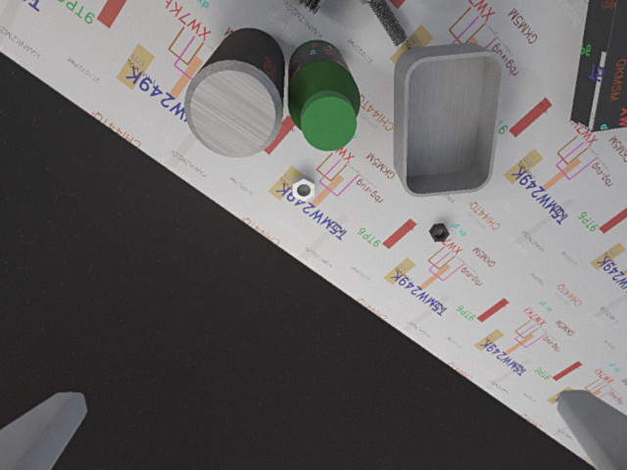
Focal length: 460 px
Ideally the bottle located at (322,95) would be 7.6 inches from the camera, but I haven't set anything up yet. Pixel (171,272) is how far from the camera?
52.6 inches

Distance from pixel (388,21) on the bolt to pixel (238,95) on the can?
6.2 inches

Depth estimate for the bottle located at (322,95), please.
9.5 inches

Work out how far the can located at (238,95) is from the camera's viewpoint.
9.4 inches

